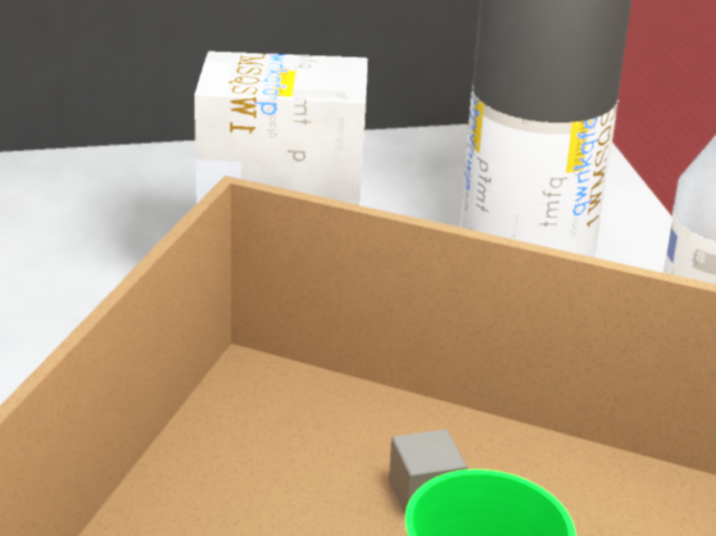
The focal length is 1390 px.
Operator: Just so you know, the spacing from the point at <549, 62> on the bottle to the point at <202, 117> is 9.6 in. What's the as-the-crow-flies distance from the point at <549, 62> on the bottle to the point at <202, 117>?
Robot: 9.6 in
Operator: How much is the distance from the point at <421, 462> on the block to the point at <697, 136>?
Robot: 97.9 in
